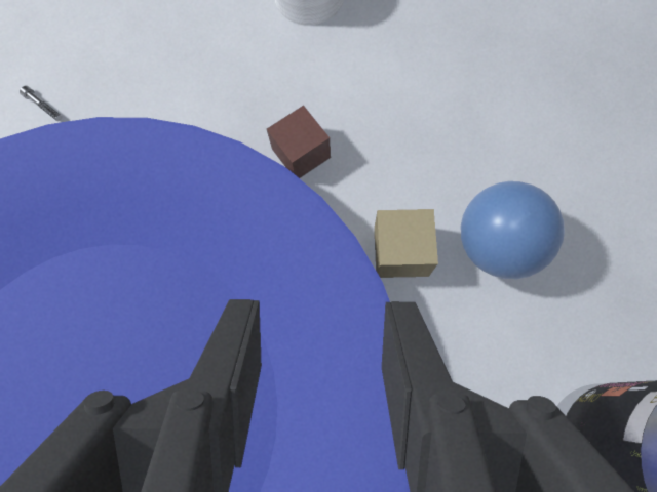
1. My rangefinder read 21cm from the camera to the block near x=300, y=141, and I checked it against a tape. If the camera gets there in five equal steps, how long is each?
4.2cm.
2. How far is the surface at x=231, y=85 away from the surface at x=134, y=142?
5.3cm.
